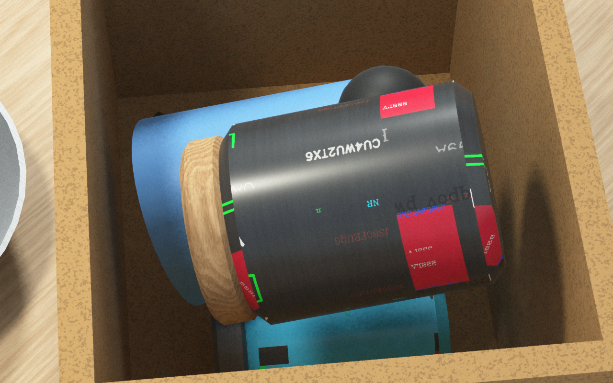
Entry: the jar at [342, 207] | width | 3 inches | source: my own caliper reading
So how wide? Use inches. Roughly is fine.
3 inches
